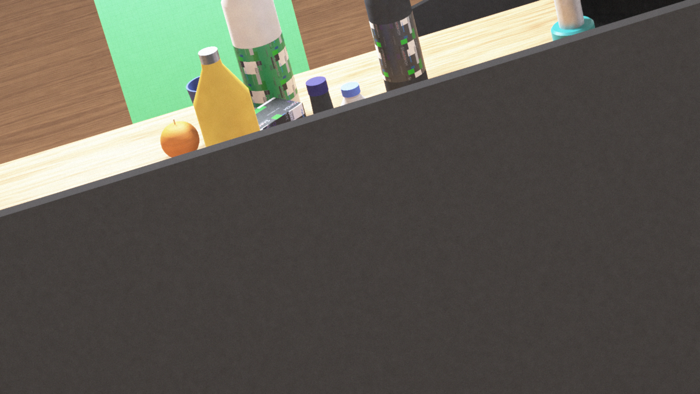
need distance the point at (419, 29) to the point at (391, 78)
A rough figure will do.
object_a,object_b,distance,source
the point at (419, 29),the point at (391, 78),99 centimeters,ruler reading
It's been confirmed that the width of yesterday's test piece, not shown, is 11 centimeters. 99 centimeters
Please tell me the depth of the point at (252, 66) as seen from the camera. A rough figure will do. roughly 335 centimeters
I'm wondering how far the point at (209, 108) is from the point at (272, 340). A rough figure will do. roughly 57 centimeters
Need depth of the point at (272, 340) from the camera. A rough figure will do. roughly 248 centimeters
